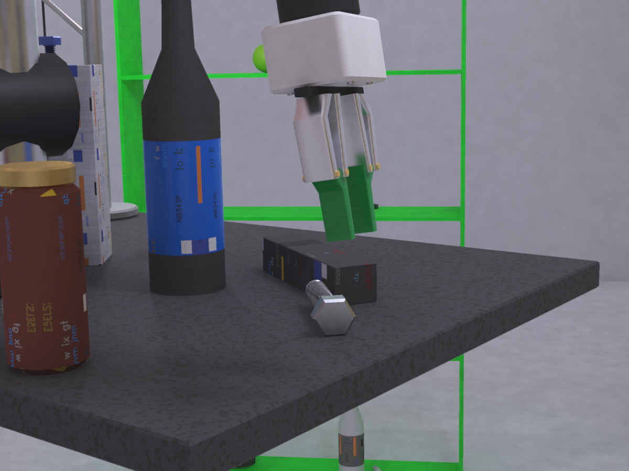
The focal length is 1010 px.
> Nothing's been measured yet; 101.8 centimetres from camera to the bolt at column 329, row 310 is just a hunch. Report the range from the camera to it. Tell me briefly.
About 81.9 centimetres from the camera.
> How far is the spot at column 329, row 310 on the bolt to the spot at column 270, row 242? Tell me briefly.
25.2 centimetres
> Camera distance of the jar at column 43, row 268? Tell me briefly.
Around 71.8 centimetres.
